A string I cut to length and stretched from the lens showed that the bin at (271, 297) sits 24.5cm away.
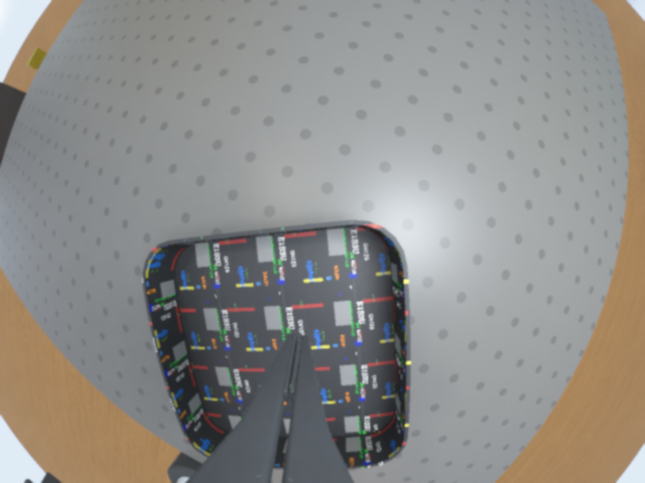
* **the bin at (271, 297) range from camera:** 24.5cm.
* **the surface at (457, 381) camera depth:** 23.9cm.
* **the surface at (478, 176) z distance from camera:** 23.5cm.
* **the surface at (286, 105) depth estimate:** 24.4cm.
